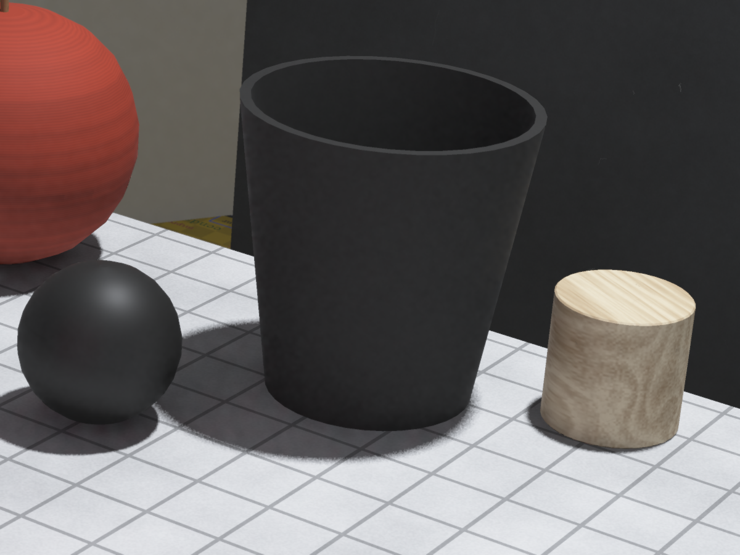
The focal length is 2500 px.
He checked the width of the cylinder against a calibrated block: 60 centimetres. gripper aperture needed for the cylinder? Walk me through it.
60 centimetres can't be right, so I'll go by the picture.
Depth: about 67.1 cm
Endpoints: (548, 349), (686, 369)
Size in the image = sqrt((686 - 548)^2 + (369 - 349)^2) = 139 px
True size = depth * size in the image / focal length = 67.1 * 139 / 2500 = 3.7 cm
